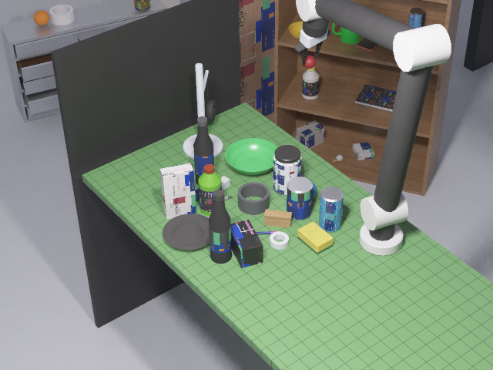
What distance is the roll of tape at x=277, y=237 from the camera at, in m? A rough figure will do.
2.7 m
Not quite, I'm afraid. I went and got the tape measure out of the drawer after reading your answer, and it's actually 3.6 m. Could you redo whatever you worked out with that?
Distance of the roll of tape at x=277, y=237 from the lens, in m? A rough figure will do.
3.6 m
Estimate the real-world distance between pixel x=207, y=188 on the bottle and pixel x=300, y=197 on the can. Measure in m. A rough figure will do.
0.4 m
